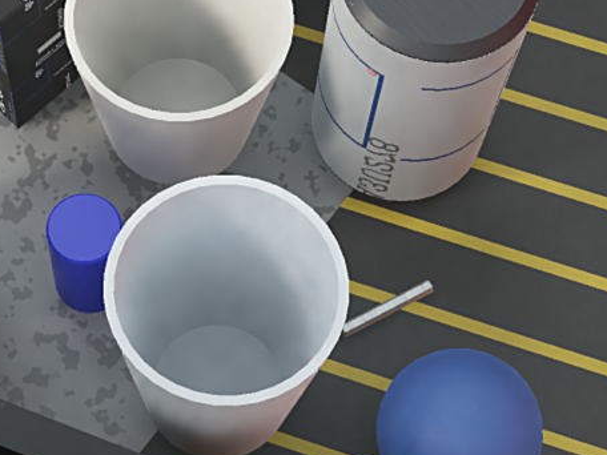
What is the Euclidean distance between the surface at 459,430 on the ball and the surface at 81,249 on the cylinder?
14.2 cm.
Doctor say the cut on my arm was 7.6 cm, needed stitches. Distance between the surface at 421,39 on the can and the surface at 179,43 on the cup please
14.4 cm.
